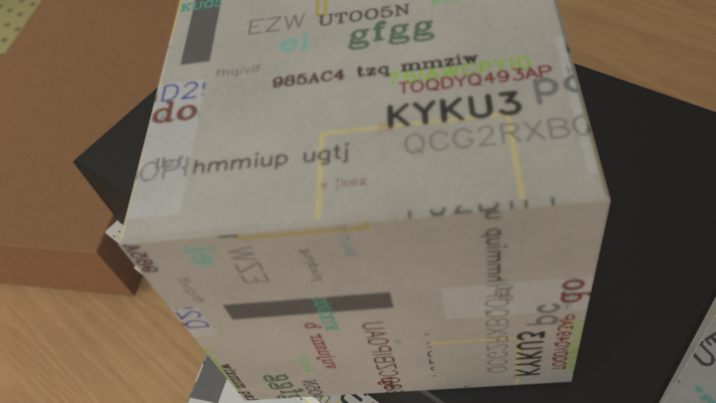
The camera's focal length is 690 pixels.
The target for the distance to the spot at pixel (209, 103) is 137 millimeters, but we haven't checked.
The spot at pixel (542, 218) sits 100 millimeters from the camera.
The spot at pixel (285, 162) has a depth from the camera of 109 millimeters.
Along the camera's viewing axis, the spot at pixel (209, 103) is 121 millimeters out.
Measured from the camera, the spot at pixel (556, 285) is 116 millimeters away.
